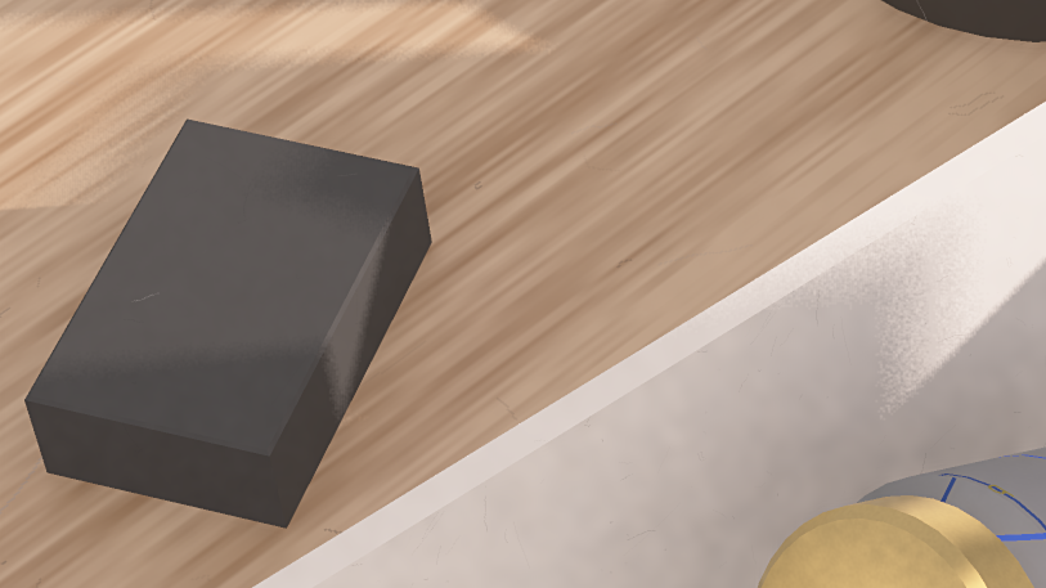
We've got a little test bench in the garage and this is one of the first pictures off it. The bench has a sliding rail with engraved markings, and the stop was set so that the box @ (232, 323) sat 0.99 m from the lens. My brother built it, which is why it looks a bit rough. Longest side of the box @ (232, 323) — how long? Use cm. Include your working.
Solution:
Distance from the camera: about 99.0 cm (given)
Opposite edges: (141, 493), (317, 146)
Span in pixels = sqrt((317 - 141)^2 + (493 - 146)^2) = 389 px
Focal length: about 3770 px
True span = distance from the camera * span in pixels / focal length = 99.0 * 389 / 3770 = 10.2 cm
